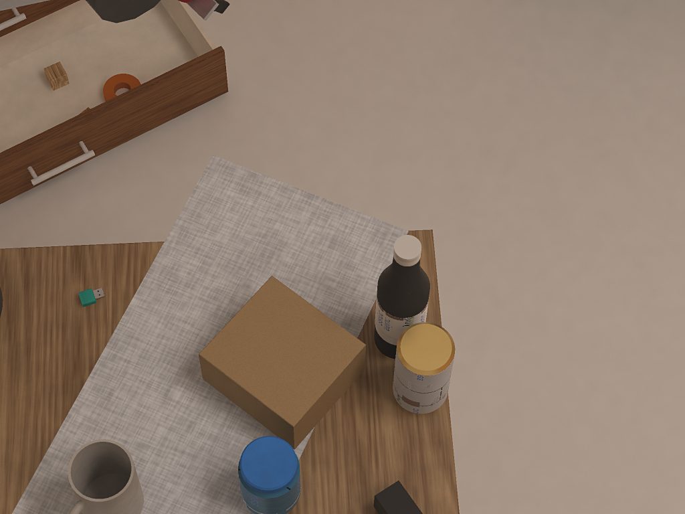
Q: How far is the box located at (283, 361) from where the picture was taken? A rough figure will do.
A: 1.8 m.
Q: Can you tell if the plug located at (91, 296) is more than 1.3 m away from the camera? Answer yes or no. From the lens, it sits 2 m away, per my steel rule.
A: Yes.
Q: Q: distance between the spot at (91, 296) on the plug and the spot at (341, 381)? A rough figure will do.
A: 0.3 m.
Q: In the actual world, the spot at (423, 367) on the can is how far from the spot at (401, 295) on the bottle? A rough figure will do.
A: 0.1 m.
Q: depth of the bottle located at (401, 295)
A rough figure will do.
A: 1.8 m.
